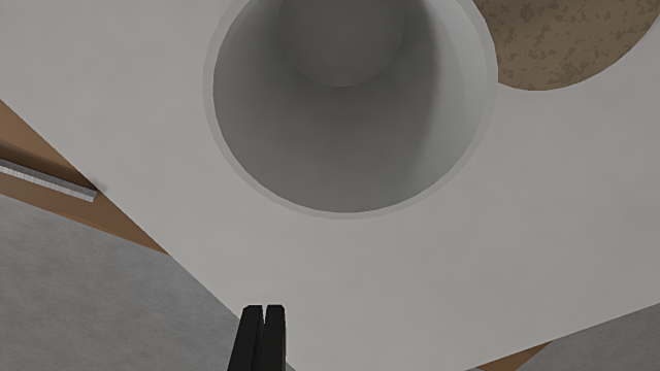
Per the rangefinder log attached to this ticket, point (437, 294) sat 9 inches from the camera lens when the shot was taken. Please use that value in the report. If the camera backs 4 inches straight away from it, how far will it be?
13 inches
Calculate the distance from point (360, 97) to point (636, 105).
4 inches
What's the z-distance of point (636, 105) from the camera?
7 inches
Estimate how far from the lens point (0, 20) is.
6 inches
